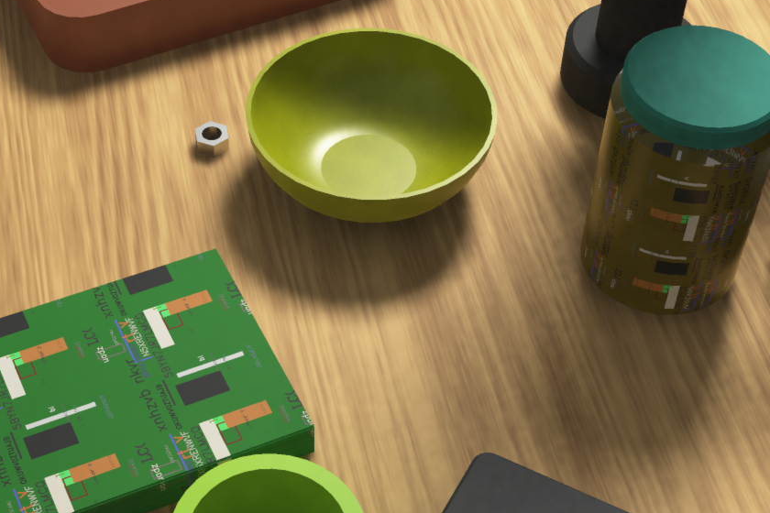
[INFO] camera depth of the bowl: 97.8 cm
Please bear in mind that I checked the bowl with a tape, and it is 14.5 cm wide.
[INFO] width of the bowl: 14.5 cm
